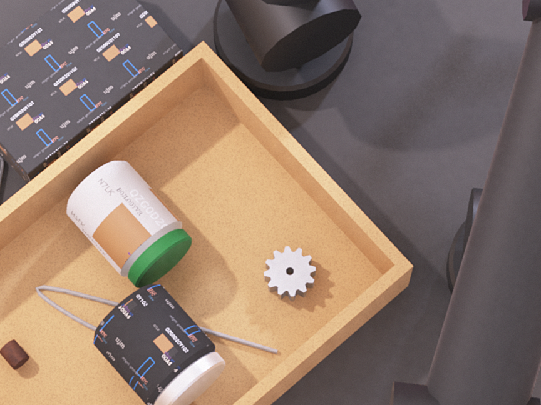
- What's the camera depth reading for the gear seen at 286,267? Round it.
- 6 feet
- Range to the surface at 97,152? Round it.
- 6 feet
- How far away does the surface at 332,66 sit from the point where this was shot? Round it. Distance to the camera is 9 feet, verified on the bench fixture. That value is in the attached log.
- 9 feet
